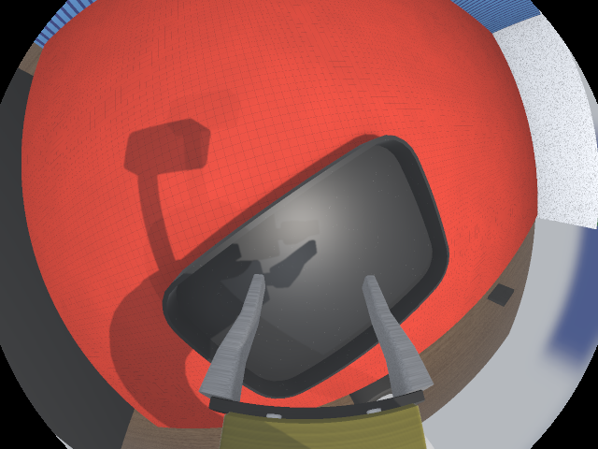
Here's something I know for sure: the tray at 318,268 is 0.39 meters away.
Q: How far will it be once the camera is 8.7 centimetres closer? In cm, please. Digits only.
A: 30.3
